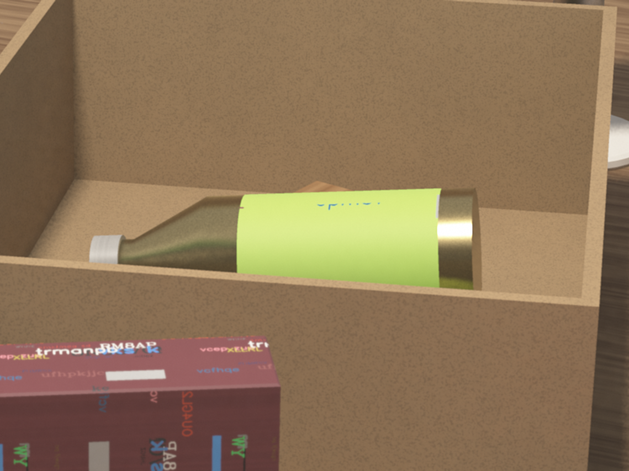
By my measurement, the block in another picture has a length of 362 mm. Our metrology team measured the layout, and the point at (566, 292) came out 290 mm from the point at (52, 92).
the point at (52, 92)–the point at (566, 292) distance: 290 mm
